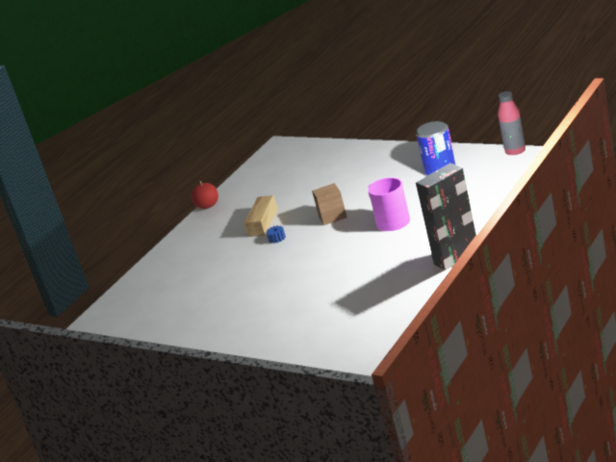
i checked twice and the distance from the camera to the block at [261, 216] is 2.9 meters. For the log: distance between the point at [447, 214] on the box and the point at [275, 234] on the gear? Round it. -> About 0.5 meters.
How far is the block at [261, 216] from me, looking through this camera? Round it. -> 2.9 meters.
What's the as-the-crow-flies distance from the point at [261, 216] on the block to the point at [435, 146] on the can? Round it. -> About 0.4 meters.
